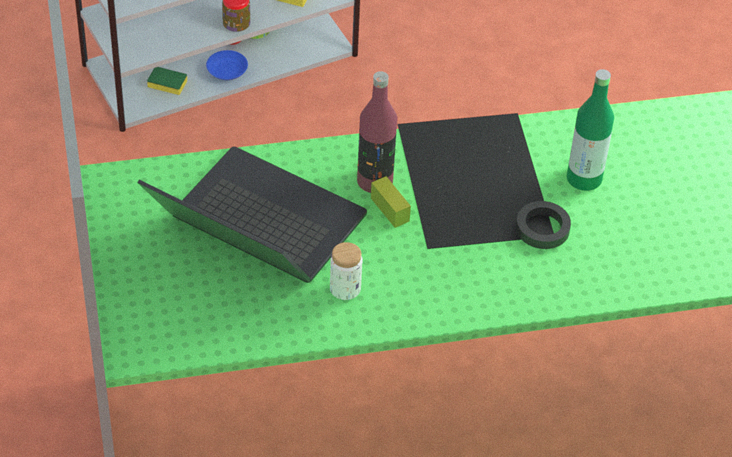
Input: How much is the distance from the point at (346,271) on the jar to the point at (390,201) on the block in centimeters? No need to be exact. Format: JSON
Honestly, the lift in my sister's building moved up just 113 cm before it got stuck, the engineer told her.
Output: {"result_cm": 25}
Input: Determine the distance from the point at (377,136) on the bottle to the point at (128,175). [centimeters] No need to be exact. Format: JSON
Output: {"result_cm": 54}
